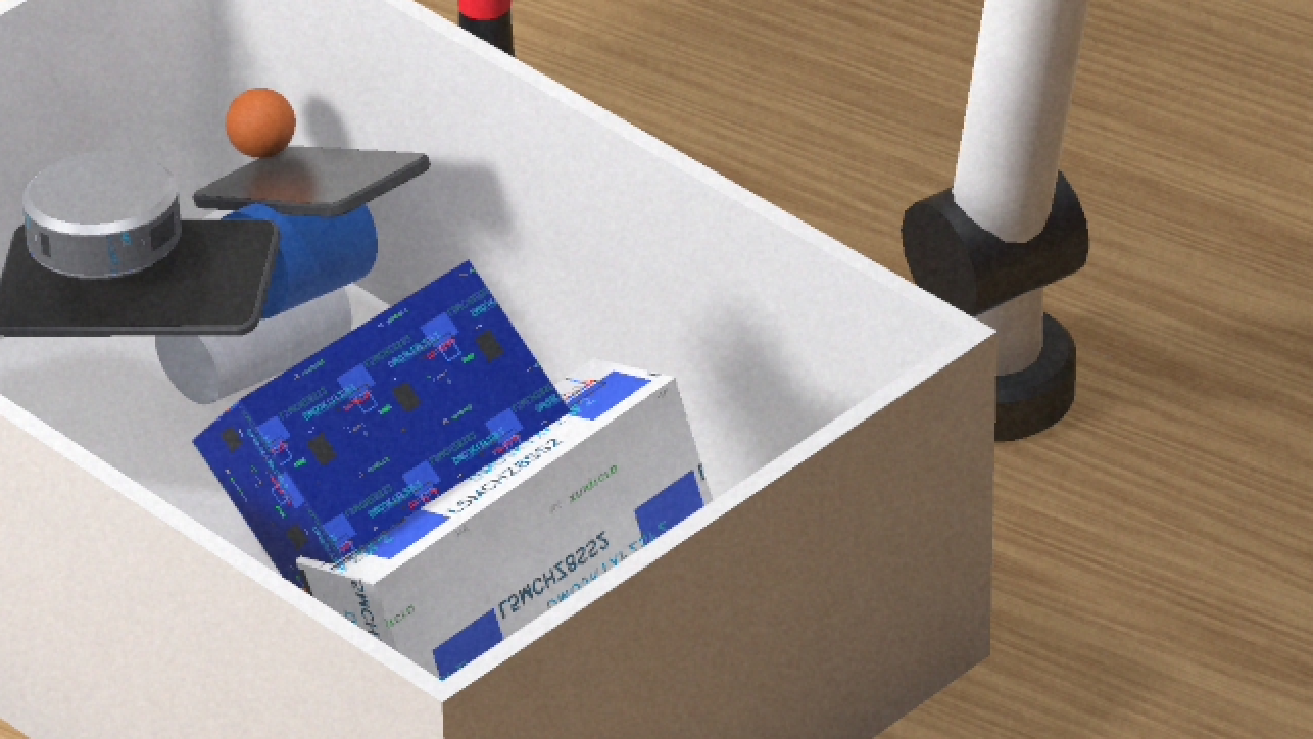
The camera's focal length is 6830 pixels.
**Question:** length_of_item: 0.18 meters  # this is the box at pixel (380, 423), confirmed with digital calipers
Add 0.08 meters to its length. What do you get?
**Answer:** 0.26 meters

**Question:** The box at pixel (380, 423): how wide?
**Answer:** around 0.1 meters

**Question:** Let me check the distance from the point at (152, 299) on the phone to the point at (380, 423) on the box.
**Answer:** around 0.27 meters

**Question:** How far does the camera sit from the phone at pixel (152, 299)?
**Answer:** around 3.81 meters

